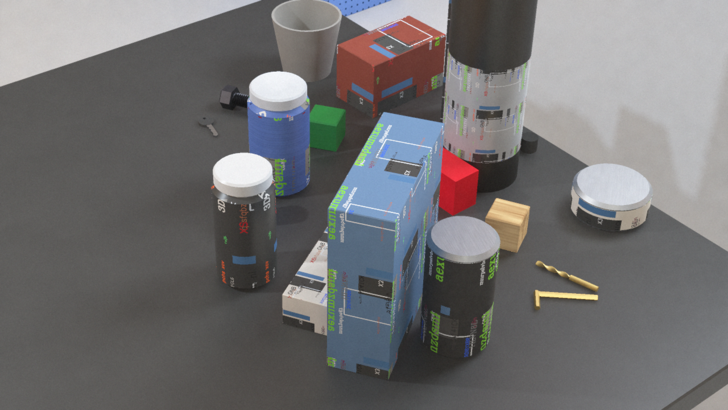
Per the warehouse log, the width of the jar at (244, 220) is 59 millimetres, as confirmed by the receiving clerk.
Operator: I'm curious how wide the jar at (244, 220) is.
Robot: 59 millimetres
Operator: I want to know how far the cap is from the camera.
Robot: about 1403 millimetres
